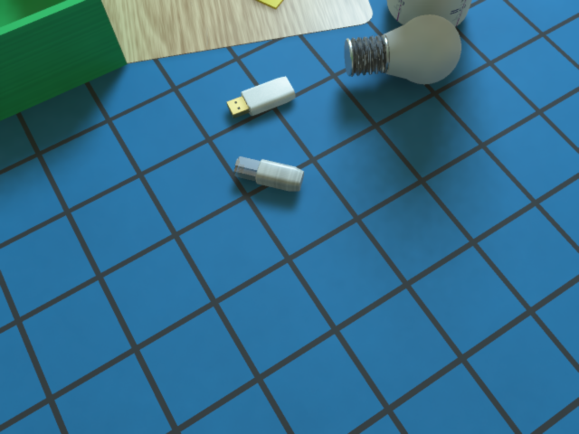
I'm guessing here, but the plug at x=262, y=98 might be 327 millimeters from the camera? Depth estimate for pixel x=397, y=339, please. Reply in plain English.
Measured from the camera, pixel x=397, y=339 is 308 millimeters away.
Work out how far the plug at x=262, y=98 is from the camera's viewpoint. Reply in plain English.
The plug at x=262, y=98 has a depth from the camera of 370 millimeters.
